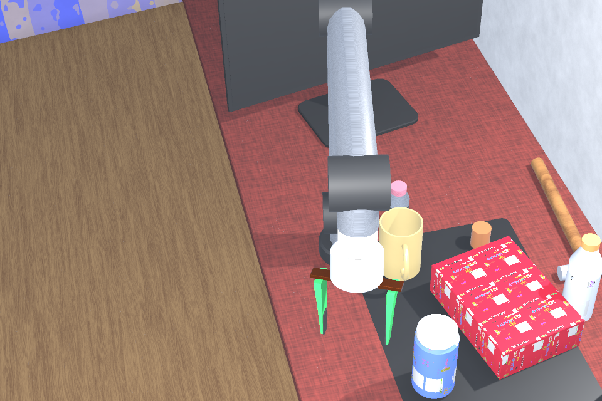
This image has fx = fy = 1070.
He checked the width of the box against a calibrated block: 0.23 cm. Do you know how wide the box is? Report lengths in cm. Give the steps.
0.23 cm can't be right, so I'll go by the picture.
Distance ~ 181.3 cm
Edges: (466, 252), (548, 358)
Size in the image = sqrt((548 - 466)**2 + (358 - 252)**2) = 134 px
Actual size = distance * size in the image / focal length = 181.3 * 134 / 1070 = 22.7 cm
